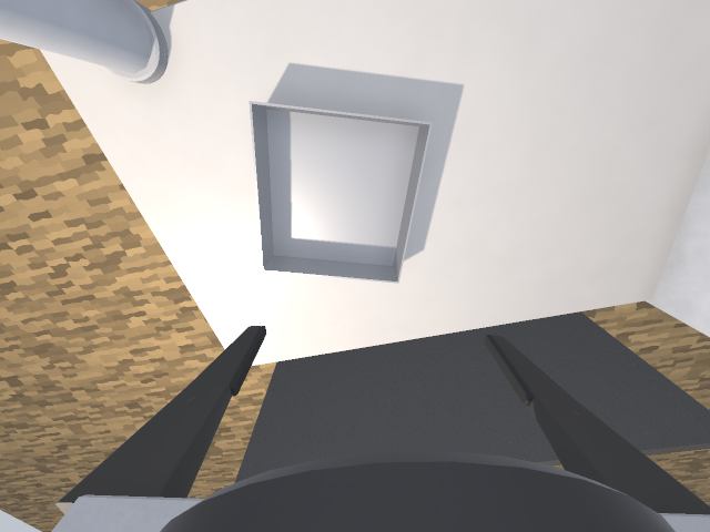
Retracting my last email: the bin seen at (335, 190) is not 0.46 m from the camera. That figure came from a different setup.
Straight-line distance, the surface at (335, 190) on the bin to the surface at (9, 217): 1.91 m.
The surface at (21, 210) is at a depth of 1.247 m.
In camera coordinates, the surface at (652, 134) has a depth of 0.38 m.
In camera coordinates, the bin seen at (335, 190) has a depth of 0.413 m.
